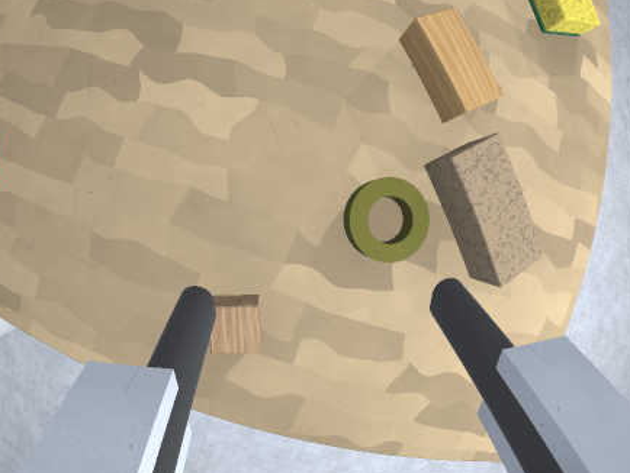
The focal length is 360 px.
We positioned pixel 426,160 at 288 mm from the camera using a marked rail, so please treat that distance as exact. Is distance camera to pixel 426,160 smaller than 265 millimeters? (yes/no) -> no
